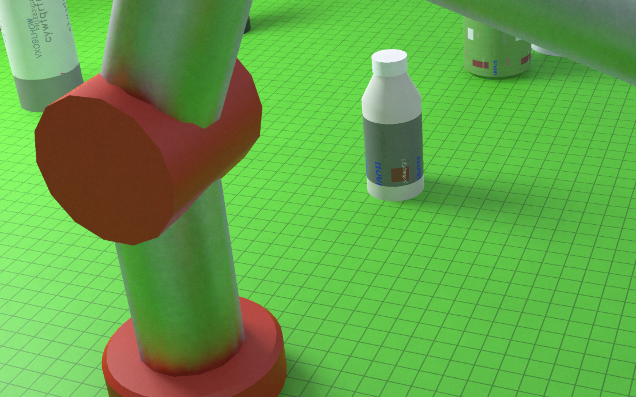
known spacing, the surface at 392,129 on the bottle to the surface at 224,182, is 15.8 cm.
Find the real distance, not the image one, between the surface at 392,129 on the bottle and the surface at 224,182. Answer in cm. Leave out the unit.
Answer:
15.8
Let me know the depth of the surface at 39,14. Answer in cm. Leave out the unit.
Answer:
90.7
